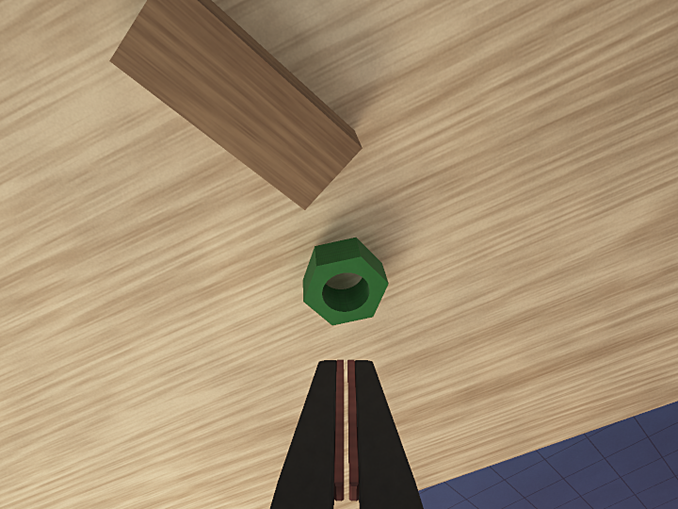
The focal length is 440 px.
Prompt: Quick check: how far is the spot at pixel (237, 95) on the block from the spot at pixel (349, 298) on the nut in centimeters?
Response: 8cm

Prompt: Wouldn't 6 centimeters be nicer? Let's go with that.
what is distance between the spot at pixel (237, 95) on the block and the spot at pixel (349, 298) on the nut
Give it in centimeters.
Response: 8cm

